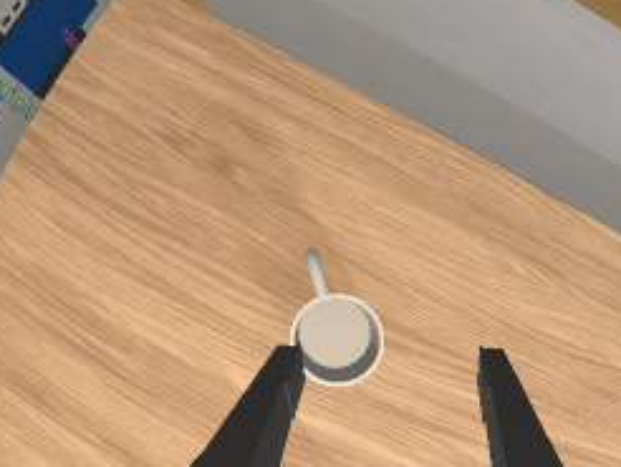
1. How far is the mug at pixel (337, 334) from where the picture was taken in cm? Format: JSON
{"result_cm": 42.8}
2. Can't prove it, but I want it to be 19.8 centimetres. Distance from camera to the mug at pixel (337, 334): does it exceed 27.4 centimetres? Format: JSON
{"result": true}
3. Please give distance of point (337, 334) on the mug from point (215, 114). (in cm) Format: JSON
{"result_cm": 21.8}
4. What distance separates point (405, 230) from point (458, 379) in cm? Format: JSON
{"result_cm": 13.8}
